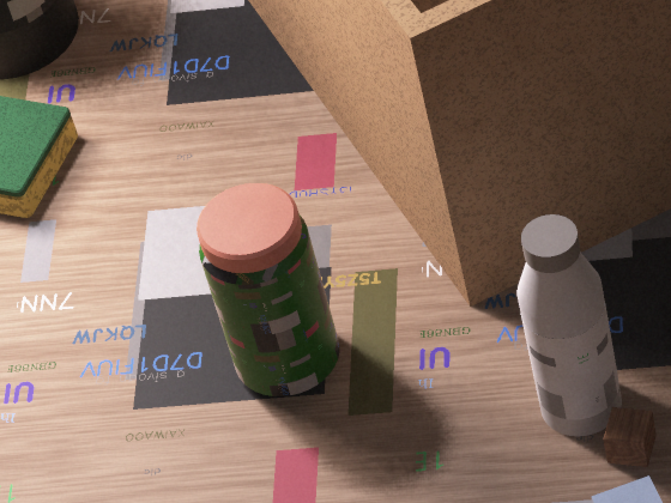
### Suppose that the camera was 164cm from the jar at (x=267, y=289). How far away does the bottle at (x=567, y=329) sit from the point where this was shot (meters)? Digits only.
1.59

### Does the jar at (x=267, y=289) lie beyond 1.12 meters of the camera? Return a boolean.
True

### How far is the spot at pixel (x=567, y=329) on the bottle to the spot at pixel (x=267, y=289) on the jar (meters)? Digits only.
0.17

